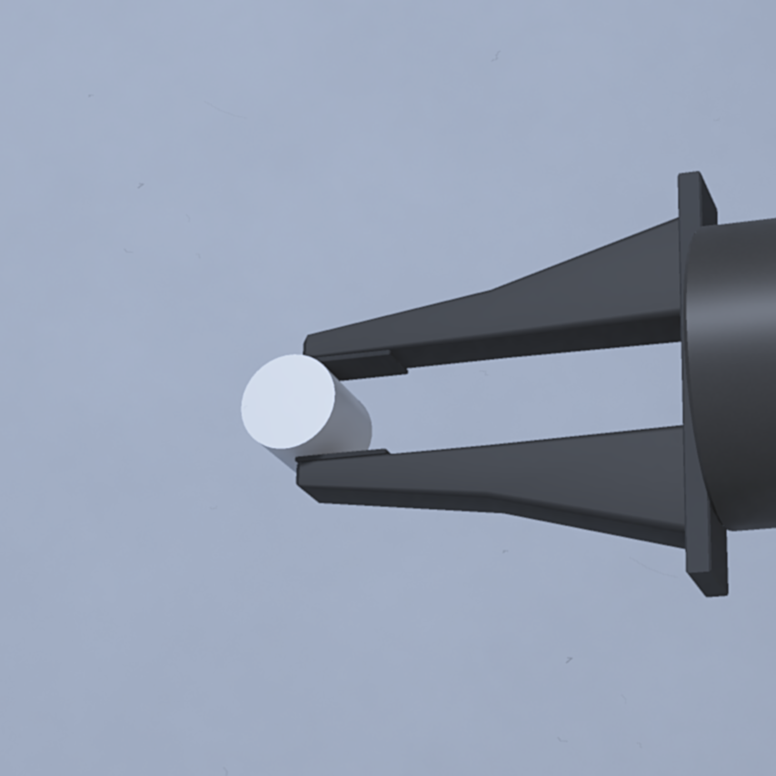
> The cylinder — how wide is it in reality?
29 mm.
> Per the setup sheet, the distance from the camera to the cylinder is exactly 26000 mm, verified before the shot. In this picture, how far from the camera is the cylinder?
About 494 mm, going by the photo. Is 26000 mm a typo?
